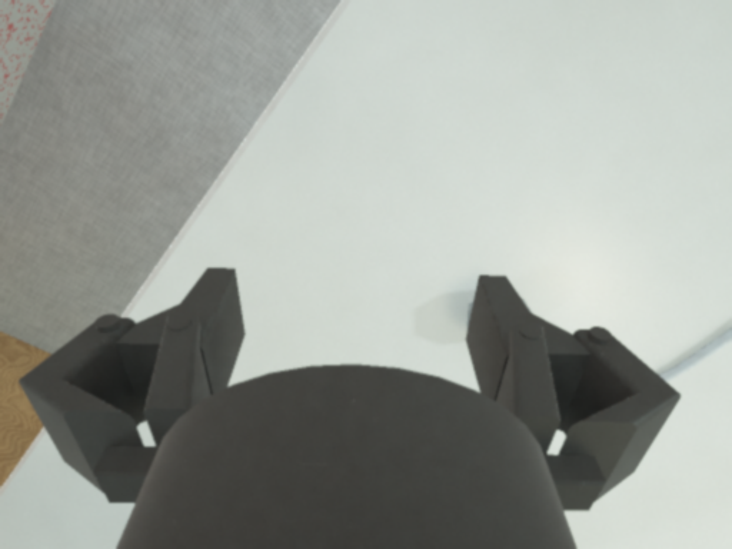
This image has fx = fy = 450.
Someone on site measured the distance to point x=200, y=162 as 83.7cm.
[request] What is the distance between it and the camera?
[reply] 83.7cm.
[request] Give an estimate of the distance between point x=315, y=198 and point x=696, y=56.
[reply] 14.3cm
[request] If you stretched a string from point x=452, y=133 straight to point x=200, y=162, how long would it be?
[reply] It comes to 76.8cm.
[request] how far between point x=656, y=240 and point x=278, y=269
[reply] Straight line: 16.3cm.
